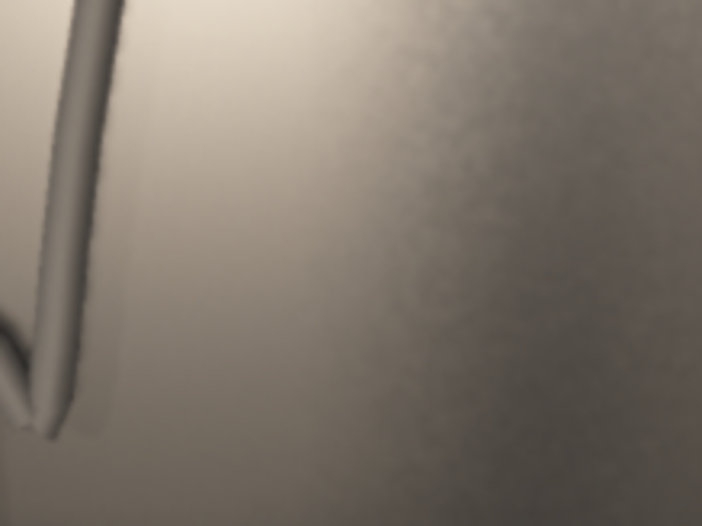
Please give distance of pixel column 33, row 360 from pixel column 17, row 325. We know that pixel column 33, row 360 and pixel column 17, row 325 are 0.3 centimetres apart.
0.3 centimetres
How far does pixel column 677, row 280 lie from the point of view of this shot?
11.4 centimetres
